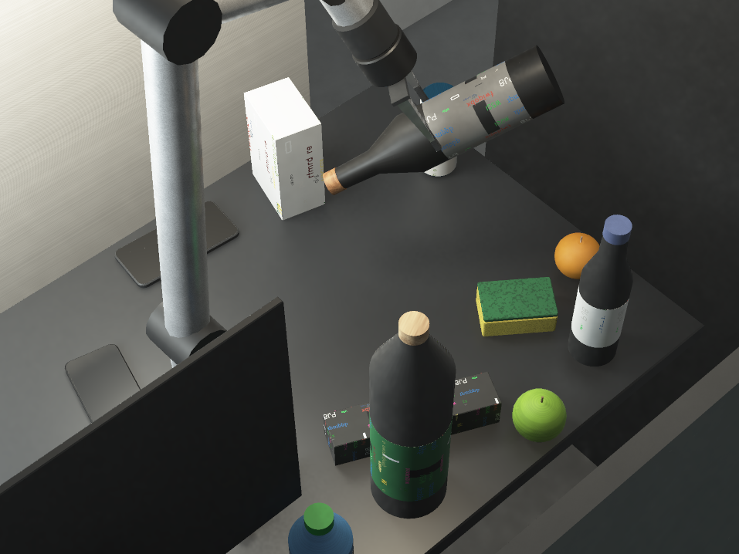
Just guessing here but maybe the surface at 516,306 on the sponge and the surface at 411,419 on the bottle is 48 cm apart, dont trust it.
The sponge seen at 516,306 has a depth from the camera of 162 cm.
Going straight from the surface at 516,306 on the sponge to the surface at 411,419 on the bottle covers 35 cm.
